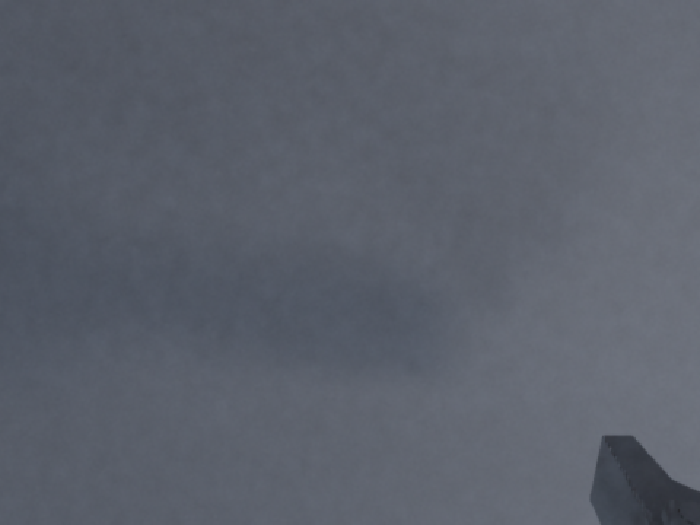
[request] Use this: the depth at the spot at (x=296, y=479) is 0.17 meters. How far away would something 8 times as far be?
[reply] 1.36 meters
